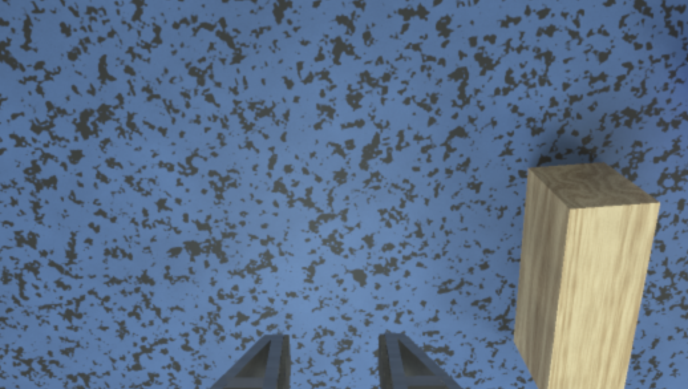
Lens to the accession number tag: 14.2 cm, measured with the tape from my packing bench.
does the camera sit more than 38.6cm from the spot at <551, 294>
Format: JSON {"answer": false}
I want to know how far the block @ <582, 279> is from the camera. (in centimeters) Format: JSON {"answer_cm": 24.5}
